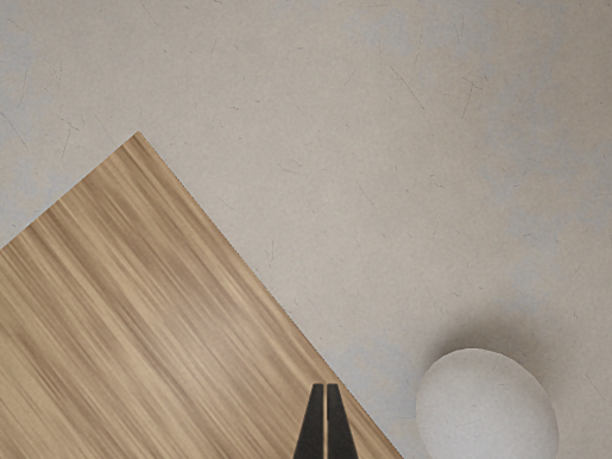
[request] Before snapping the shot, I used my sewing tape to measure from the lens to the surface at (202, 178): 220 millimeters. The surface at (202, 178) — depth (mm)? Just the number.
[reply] 220
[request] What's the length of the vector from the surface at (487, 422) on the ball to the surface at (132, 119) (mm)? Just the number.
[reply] 247
